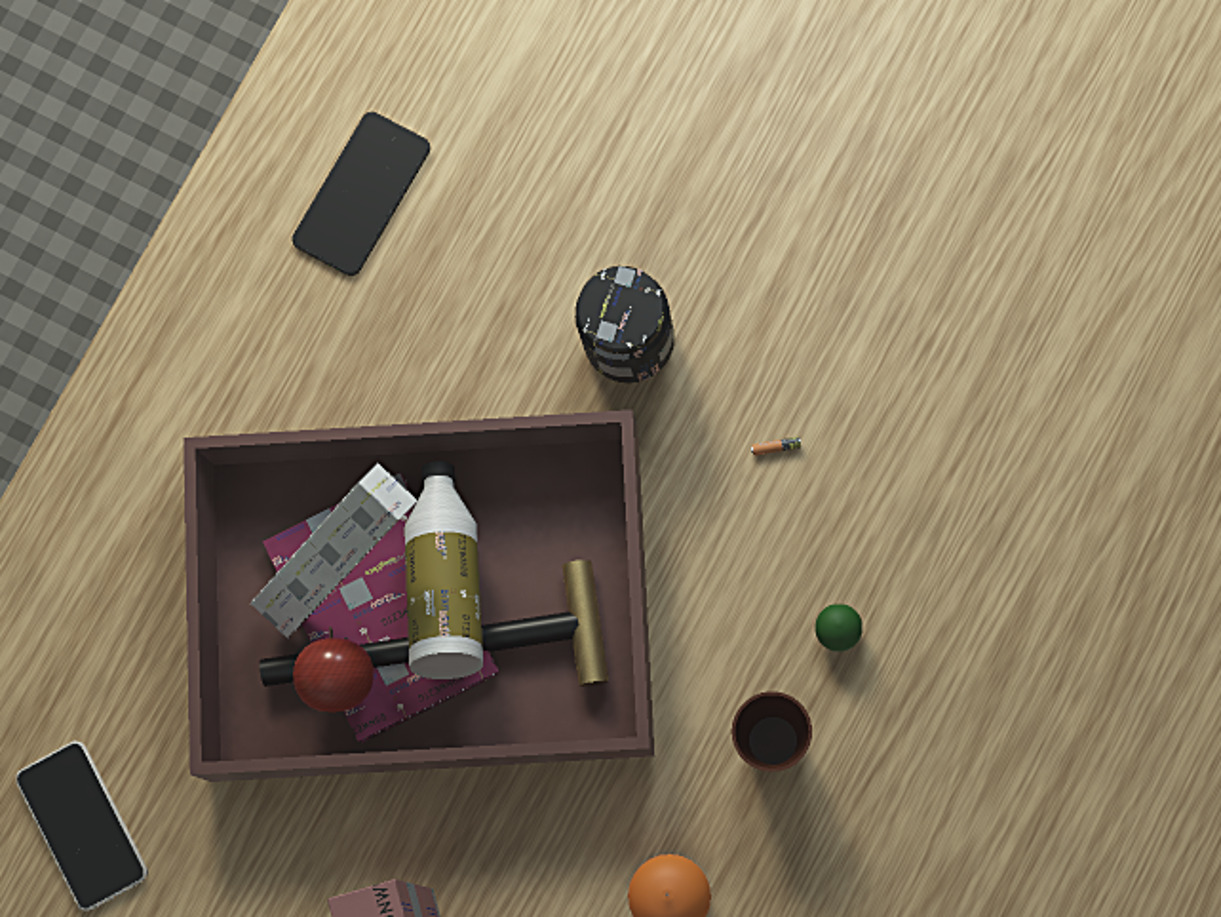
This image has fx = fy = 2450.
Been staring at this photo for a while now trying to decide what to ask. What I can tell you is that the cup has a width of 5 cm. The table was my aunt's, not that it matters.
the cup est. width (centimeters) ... 5
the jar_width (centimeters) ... 6
